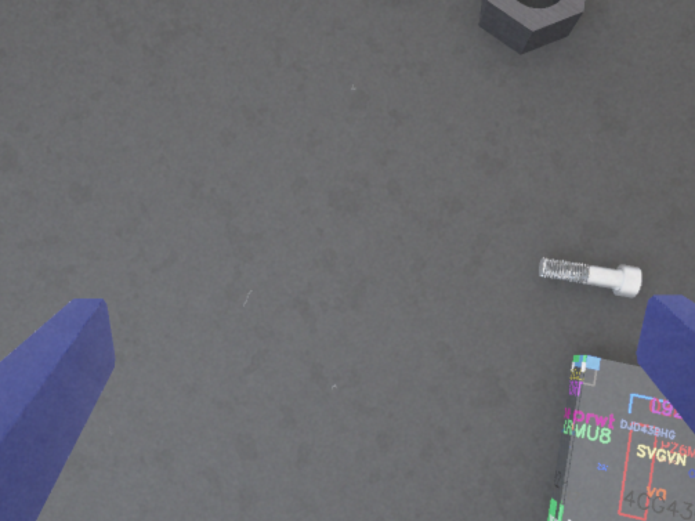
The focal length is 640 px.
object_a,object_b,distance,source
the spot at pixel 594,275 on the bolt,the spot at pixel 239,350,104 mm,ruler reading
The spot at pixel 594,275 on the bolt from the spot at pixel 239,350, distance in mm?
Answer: 104 millimeters.
